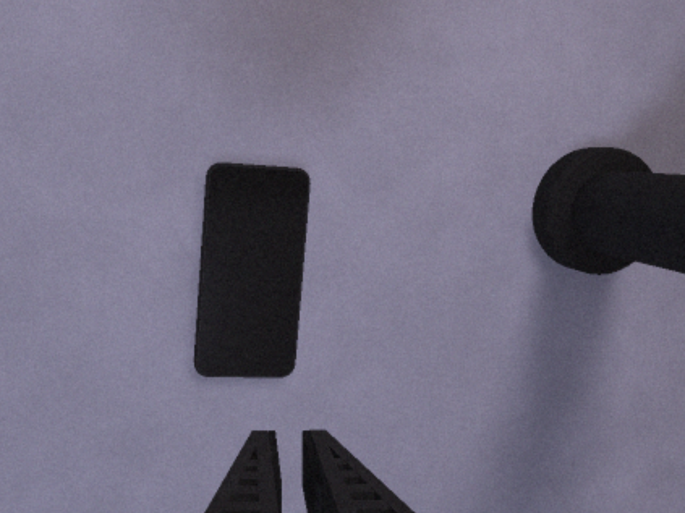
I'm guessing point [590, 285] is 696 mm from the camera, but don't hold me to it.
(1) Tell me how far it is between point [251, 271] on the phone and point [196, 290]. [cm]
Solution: 3.9cm.
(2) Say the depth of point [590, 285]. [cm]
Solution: 49.6cm.
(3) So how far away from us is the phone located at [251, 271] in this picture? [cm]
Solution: 40.6cm.
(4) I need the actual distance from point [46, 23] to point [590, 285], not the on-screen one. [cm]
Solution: 41.9cm.
